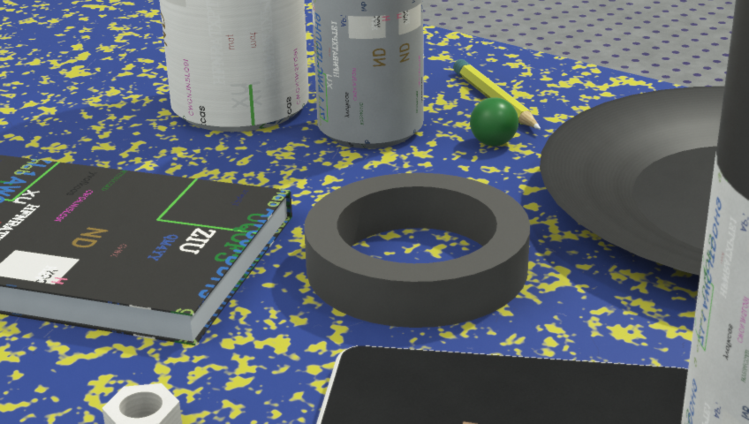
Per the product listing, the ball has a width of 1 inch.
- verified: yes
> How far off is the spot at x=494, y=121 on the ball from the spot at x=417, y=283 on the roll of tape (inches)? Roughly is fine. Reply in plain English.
Straight line: 7 inches.
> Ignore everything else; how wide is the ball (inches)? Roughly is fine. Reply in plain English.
1 inch
